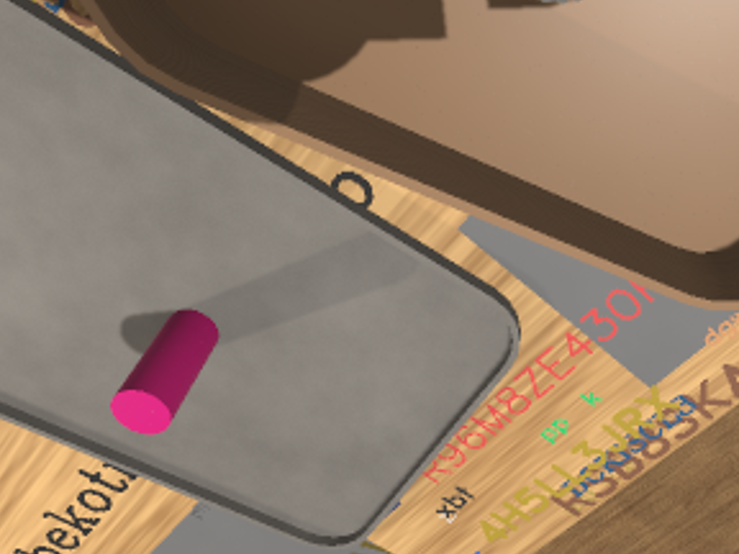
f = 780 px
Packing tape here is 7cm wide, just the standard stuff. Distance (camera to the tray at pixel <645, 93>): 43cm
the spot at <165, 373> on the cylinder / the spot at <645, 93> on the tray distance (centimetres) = 32
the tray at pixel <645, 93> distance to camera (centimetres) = 43
